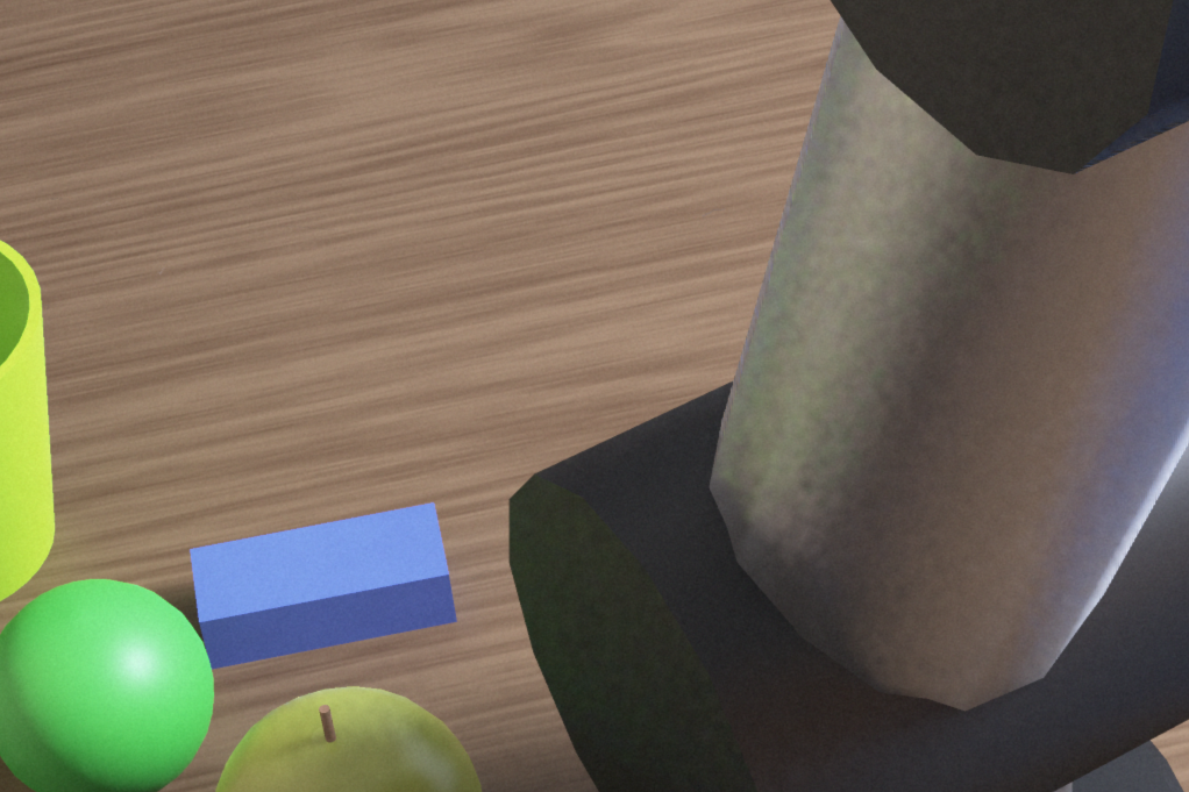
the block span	65 millimeters
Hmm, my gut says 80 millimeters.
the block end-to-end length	65 millimeters
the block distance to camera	862 millimeters
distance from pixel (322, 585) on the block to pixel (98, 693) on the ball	83 millimeters
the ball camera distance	798 millimeters
